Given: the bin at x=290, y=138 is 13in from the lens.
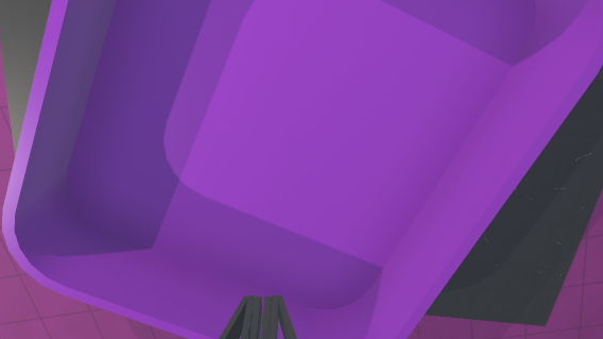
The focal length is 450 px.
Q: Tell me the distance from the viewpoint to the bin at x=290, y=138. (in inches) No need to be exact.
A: 13in.
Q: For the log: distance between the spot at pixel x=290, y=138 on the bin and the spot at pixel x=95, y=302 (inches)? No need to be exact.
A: About 7in.
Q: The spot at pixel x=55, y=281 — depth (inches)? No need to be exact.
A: About 12in.
